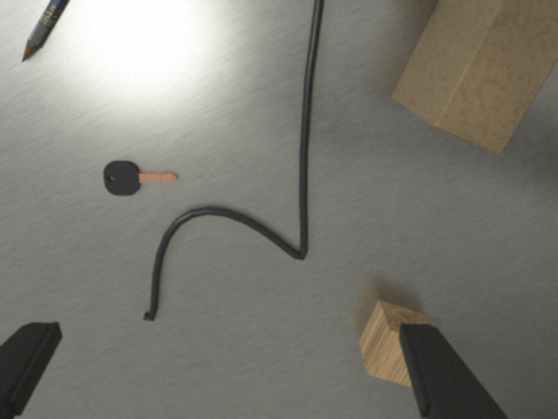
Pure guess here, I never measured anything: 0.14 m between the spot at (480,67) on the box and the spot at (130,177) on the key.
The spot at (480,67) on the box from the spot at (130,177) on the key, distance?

0.217 m

